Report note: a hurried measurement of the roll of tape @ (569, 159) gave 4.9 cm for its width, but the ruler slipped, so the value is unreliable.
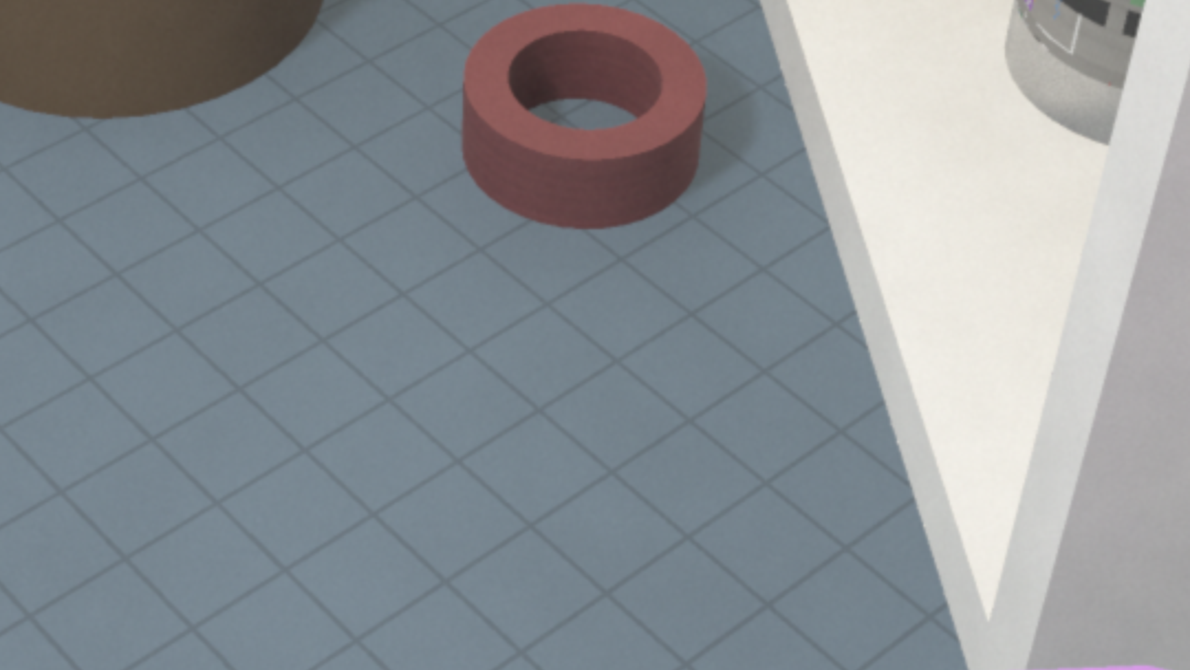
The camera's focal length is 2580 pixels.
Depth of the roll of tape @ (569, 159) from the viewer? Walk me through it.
True span ≈ 4.8 cm
Opposite edges: (464, 112), (702, 120)
Span in pixels = √((702 − 464)² + (120 − 112)²) = 238 px
Distance = focal length × true span / span in pixels = 2580 × 4.8 / 238 = 52.0 cm
